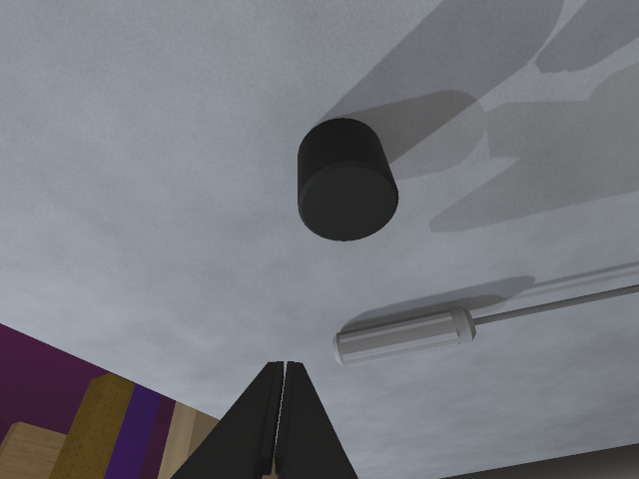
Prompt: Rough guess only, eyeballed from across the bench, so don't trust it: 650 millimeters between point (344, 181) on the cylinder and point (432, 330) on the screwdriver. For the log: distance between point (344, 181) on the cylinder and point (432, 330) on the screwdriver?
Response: approx 116 millimeters

